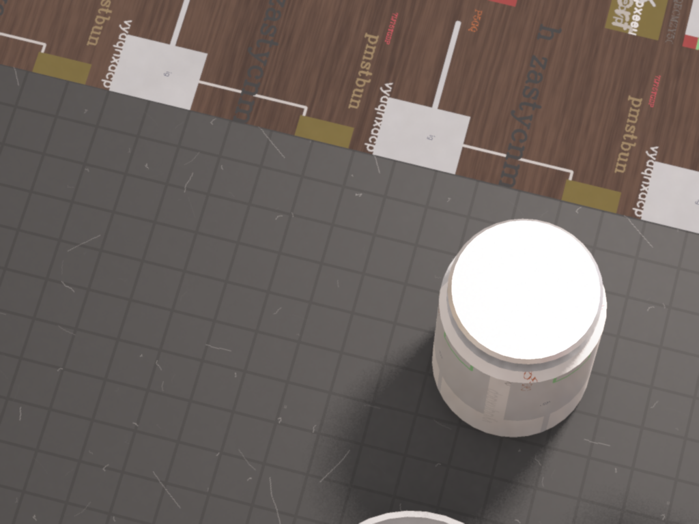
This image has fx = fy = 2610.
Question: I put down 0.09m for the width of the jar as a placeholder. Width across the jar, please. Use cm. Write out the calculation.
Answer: Depth ≈ 127.6 cm
Edges: (438, 308), (597, 347)
Size in the image = √((597 - 438)² + (347 - 308)²) = 164 px
Actual size = depth × size in the image / focal length = 127.6 × 164 / 2610 = 8.0 cm
